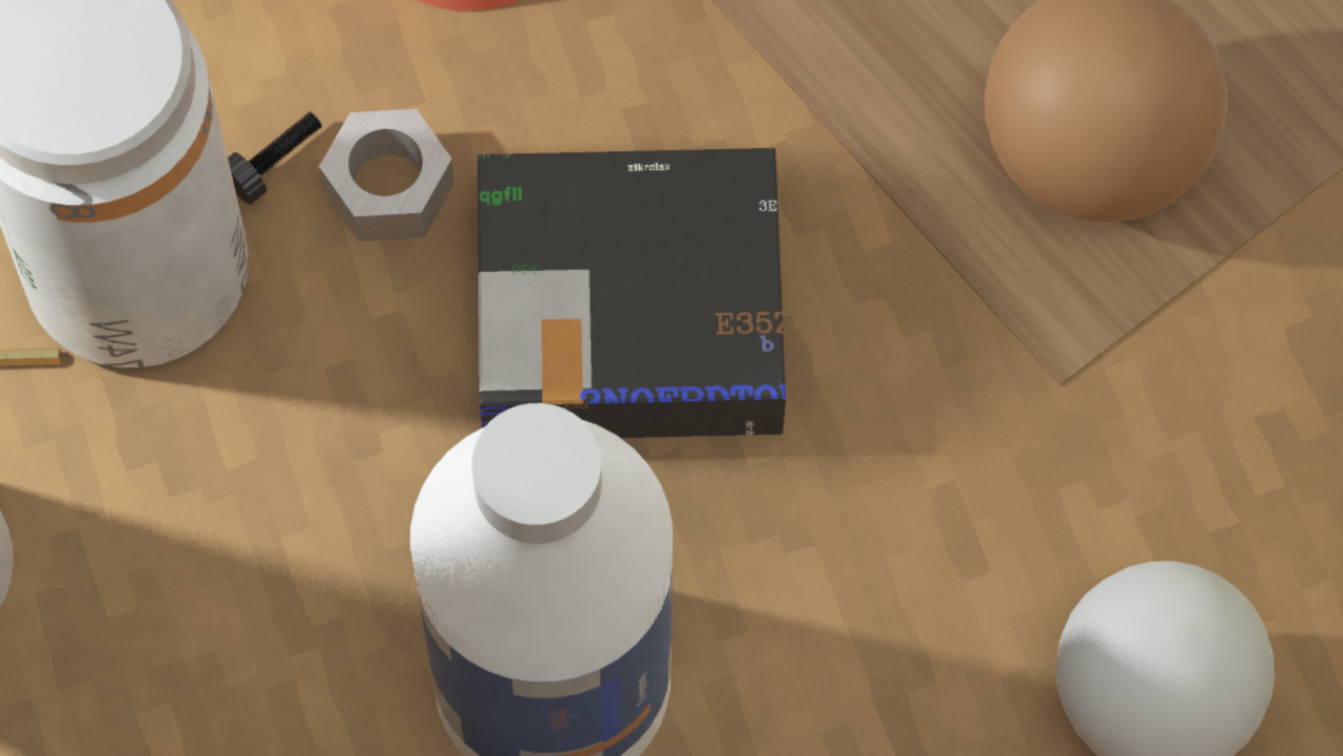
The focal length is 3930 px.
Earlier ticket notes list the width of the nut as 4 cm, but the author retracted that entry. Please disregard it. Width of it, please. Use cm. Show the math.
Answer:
Depth ≈ 109.3 cm
Edges: (321, 179), (453, 171)
Span in the image = sqrt((453 - 321)^2 + (179 - 171)^2) = 132 px
Physical span = depth * span in the image / focal length = 109.3 * 132 / 3930 = 3.7 cm
